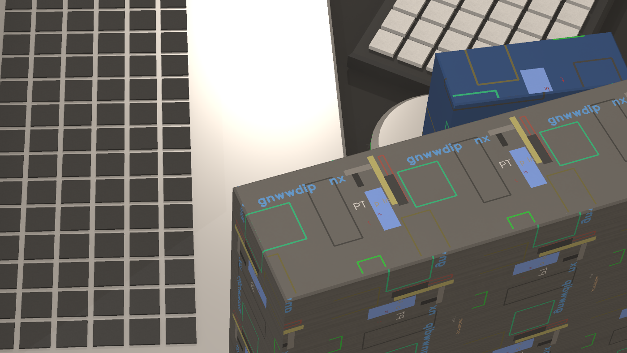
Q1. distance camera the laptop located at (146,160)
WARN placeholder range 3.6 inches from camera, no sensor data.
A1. 36 inches

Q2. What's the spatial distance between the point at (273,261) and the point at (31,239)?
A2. 13.5 inches

